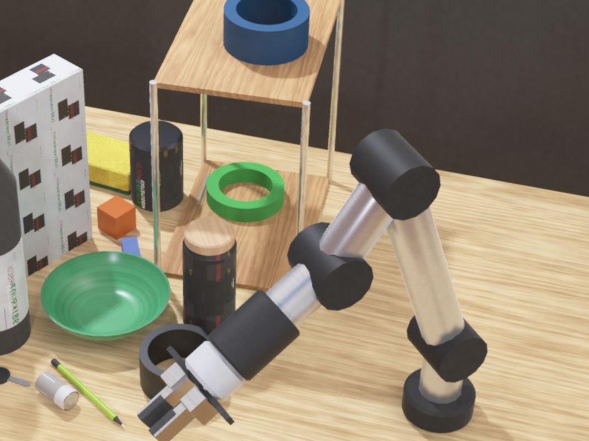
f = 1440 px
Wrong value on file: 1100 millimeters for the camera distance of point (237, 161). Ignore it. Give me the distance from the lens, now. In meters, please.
2.11

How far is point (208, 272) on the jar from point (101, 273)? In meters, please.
0.2

